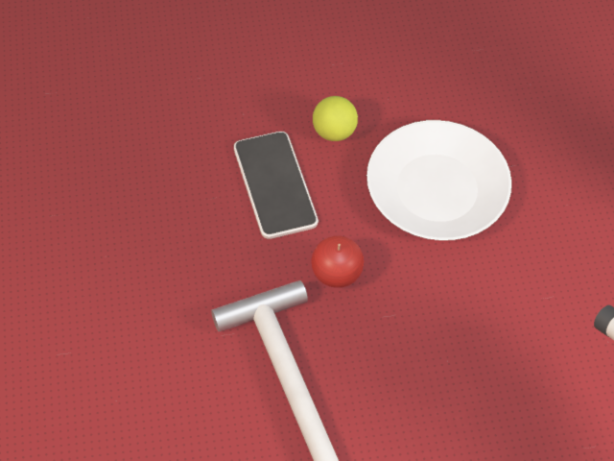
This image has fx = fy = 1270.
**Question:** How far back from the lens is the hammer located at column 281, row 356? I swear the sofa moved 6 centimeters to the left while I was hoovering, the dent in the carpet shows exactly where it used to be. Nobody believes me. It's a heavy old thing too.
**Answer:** approximately 143 centimeters

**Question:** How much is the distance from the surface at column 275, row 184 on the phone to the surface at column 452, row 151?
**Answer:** approximately 23 centimeters

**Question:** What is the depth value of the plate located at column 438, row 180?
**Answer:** approximately 158 centimeters

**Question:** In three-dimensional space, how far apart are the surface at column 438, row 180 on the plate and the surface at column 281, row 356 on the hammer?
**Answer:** approximately 32 centimeters

